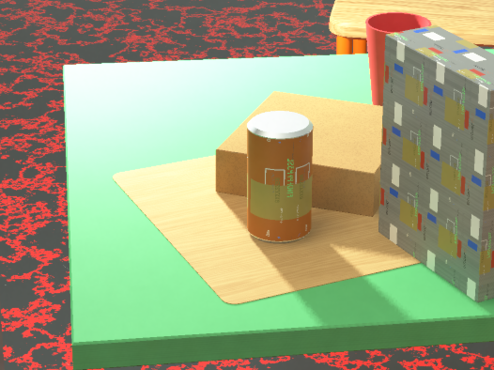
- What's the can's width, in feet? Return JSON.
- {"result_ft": 0.2}
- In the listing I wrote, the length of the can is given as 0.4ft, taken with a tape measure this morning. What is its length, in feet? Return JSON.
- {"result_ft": 0.4}
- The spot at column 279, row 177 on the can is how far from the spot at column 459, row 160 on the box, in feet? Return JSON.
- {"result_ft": 0.6}
